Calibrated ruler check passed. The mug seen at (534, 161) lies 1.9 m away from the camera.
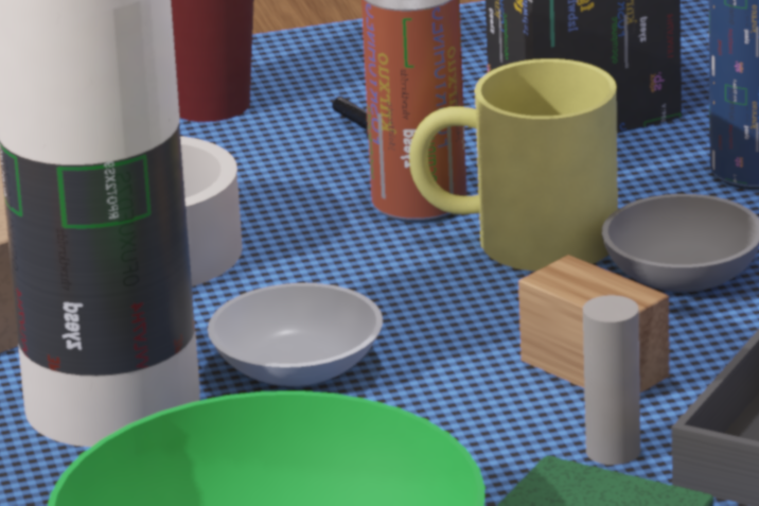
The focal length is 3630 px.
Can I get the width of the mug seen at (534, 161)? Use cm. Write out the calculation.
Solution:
Distance from the camera = 190.0 cm (given)
Endpoints: (410, 167), (616, 164)
Apparent size = √((616 − 410)² + (167 − 164)²) = 206 px
Real size = distance from the camera × apparent size ÷ focal length = 190.0 × 206 ÷ 3630 = 10.8 cm
